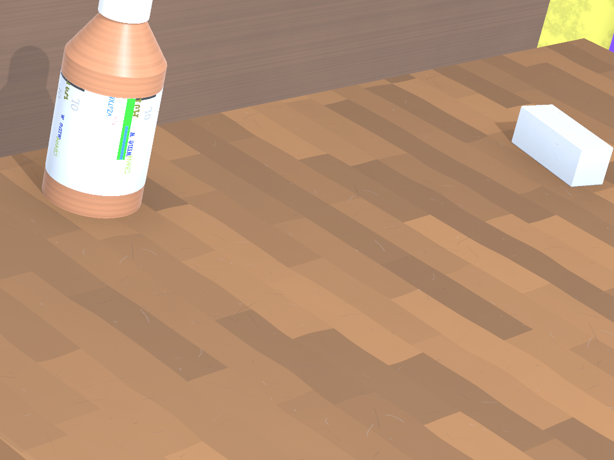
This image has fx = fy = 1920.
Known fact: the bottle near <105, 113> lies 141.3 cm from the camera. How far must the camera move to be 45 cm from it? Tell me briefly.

That would be 96.3 cm.

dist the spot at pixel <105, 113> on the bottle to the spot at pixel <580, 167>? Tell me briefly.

It comes to 47.9 cm.

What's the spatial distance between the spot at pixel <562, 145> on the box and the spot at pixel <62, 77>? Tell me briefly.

49.4 cm

